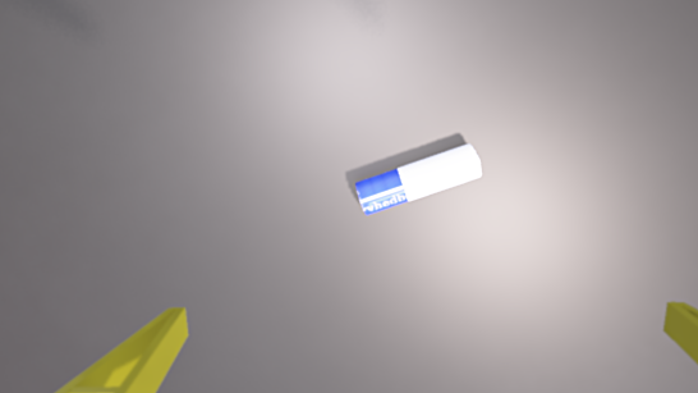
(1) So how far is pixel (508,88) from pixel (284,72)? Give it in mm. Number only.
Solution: 91
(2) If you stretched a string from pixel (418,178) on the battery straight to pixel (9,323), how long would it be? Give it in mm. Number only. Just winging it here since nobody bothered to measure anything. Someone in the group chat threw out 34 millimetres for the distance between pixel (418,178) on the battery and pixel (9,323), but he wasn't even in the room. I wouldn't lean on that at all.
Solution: 194
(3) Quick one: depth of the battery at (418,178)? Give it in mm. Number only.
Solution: 231
